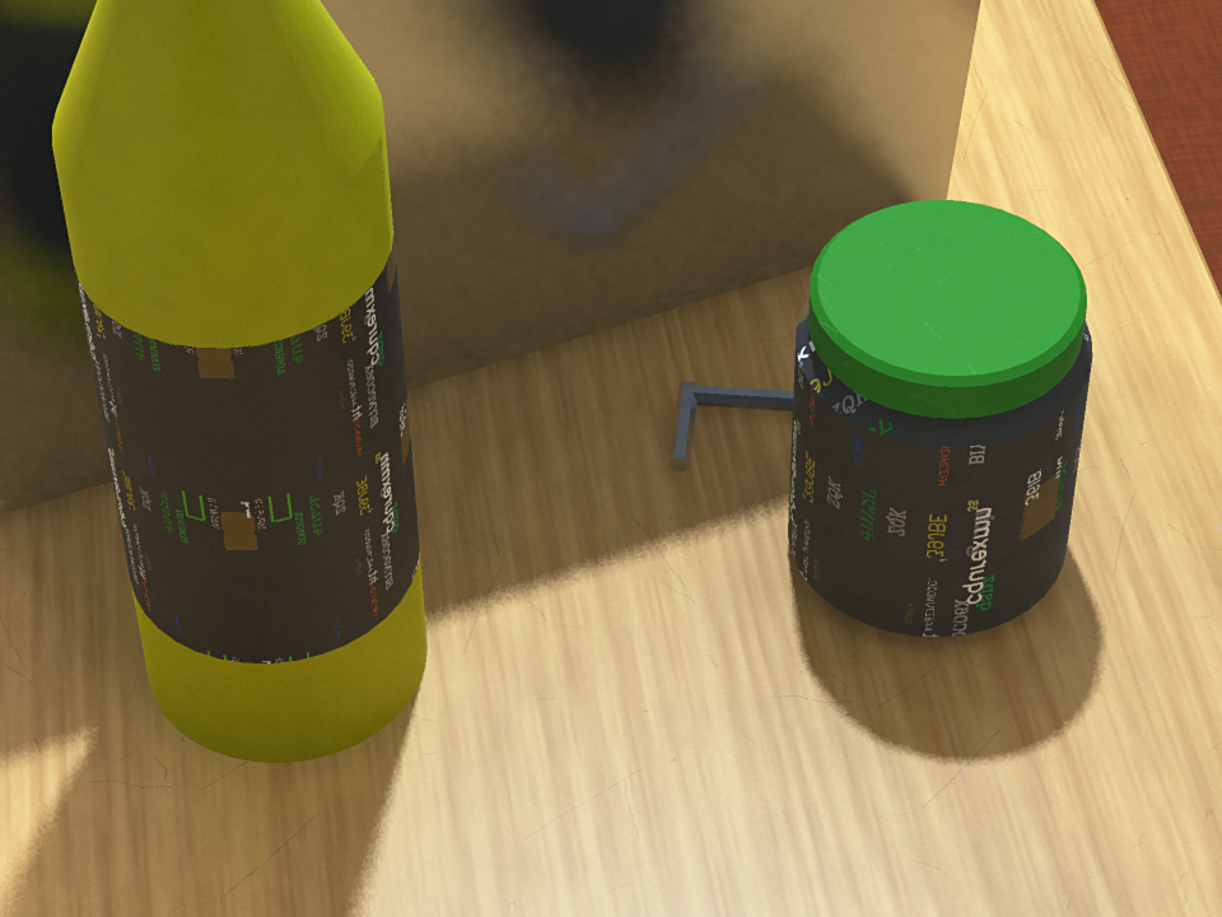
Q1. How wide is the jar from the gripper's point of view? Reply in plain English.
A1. Around 7.5 centimetres across.

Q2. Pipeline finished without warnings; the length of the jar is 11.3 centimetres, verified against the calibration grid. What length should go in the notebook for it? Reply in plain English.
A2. 11.3 centimetres.

